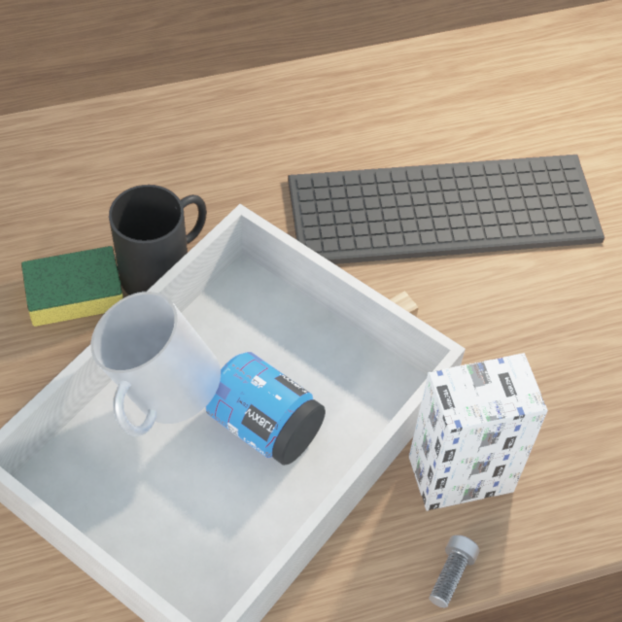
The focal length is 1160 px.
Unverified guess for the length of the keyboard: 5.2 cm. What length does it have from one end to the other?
Roughly 35.5 cm
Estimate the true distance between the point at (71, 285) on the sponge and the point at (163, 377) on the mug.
Roughly 23.4 cm
